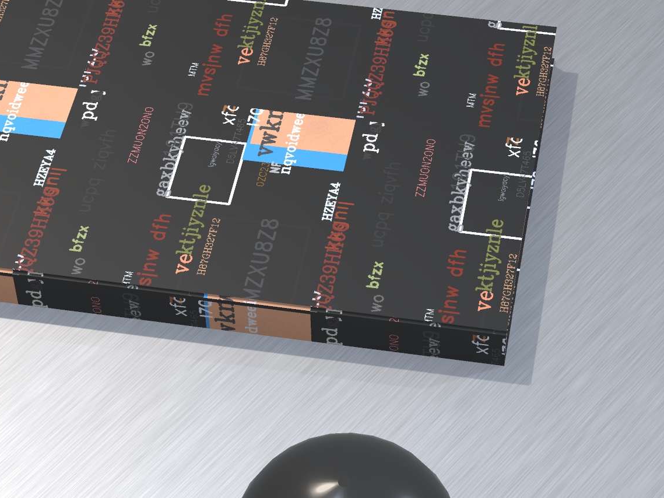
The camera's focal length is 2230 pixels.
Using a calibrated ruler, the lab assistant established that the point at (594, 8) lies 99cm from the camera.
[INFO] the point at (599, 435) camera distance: 83.4cm
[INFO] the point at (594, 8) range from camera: 99cm
